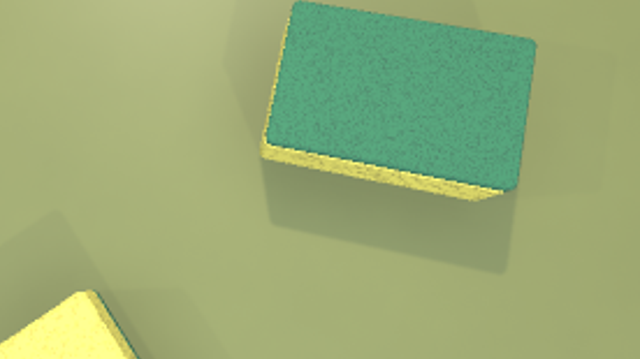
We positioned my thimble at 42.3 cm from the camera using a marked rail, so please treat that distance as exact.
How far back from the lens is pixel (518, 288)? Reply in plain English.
The depth is 30.6 cm.
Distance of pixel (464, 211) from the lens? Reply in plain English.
Maybe 30.8 cm.
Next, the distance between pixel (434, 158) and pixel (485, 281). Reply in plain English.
roughly 7.2 cm
